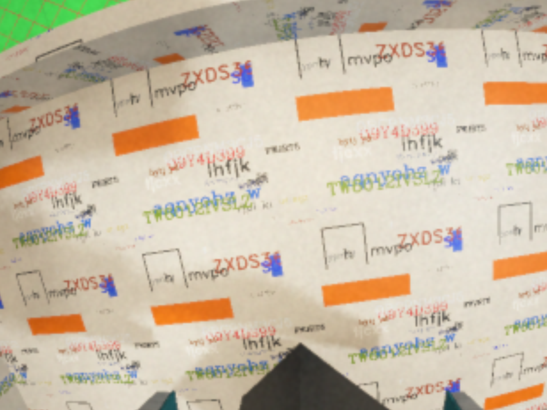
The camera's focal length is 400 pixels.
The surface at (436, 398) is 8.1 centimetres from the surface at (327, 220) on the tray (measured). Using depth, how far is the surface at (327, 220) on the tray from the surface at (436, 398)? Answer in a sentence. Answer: The direct distance between the surface at (327, 220) on the tray and the surface at (436, 398) works out to 8.1 centimetres.
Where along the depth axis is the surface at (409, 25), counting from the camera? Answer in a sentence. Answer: Measured from the camera, the surface at (409, 25) is 10.3 centimetres away.
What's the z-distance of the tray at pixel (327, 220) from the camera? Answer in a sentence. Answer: The distance between the lens and the tray at pixel (327, 220) is 12 centimetres.
